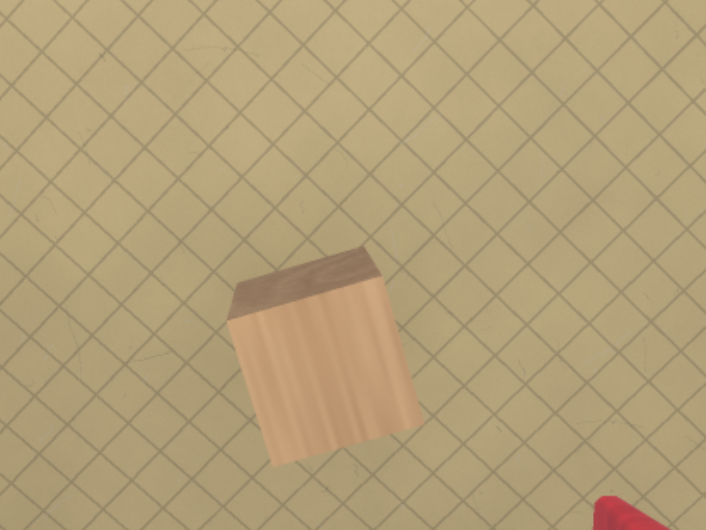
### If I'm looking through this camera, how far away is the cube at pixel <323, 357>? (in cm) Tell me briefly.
About 18.8 centimeters.

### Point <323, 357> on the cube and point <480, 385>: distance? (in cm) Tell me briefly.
It's about 7.3 centimeters.

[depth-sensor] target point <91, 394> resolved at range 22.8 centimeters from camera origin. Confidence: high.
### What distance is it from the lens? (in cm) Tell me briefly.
The answer is 22.8 centimeters.

